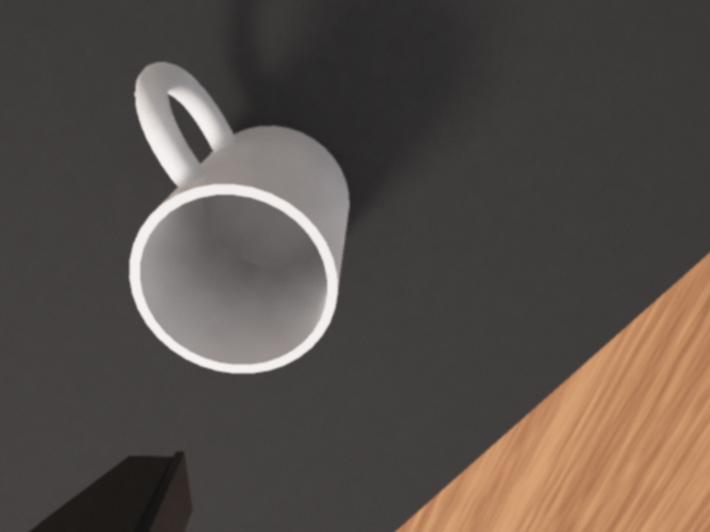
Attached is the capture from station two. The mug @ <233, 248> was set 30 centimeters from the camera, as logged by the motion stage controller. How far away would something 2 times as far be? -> 60 centimeters.
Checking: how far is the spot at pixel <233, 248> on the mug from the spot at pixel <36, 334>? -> Around 11.1 centimeters.
